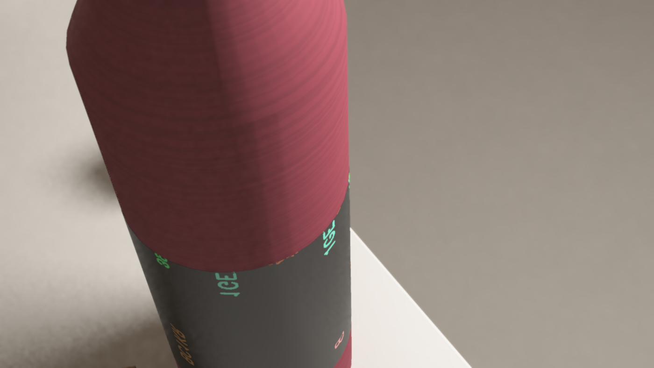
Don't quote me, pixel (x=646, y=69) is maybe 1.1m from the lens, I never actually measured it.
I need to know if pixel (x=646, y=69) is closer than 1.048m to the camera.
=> No
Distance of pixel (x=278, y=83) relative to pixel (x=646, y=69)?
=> Around 1.356m
